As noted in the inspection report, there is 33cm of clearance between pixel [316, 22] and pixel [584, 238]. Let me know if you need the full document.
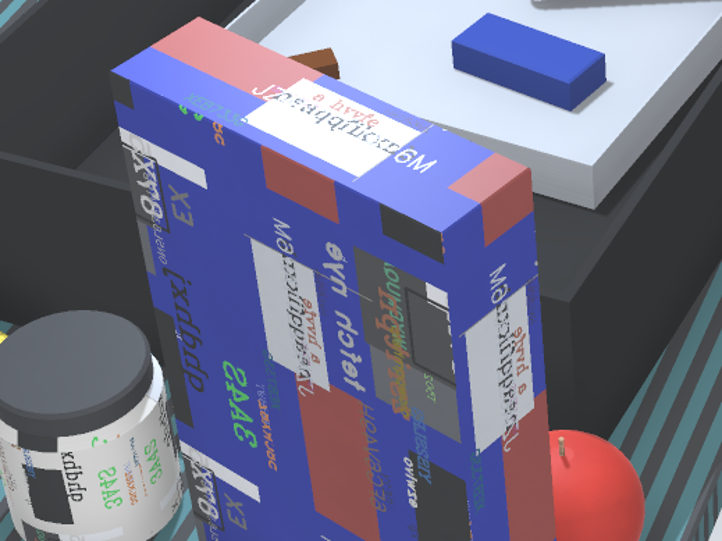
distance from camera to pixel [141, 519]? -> That's 136cm.
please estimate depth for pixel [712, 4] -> That's 175cm.
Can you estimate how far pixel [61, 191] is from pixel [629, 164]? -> I get 39cm.
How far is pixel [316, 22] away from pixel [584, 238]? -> The stated value is 33cm.
